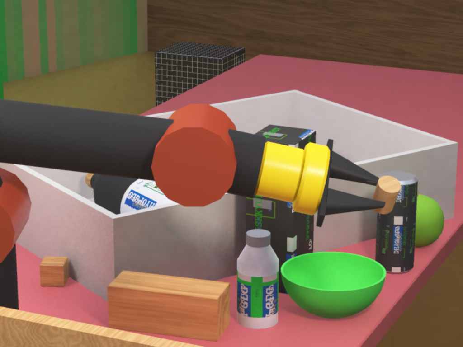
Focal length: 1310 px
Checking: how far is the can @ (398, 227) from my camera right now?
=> 1.77 m
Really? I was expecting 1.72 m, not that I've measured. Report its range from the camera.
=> 1.77 m
